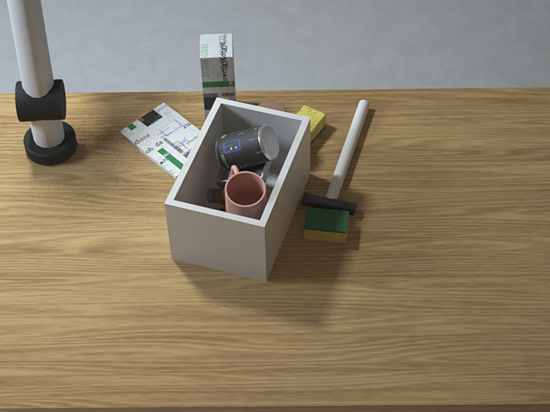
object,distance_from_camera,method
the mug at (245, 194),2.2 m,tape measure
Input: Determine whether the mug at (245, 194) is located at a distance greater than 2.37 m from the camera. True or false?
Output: False
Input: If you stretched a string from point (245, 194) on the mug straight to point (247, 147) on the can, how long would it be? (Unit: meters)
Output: 0.08 m
